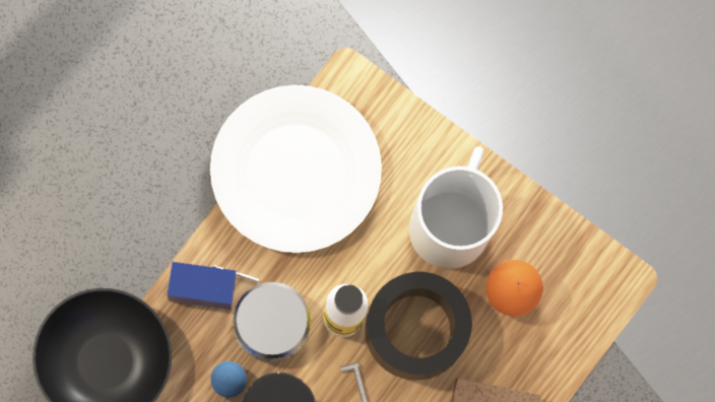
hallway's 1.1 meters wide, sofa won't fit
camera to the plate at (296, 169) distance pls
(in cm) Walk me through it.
True span ≈ 18.8 cm
Edges: (236, 109), (355, 228)
Span in pixels = √((355 − 236)² + (228 − 109)²) = 168 px
Focal length ≈ 1830 px
Depth = focal length × true span / span in pixels = 1830 × 18.8 / 168 = 204.8 cm
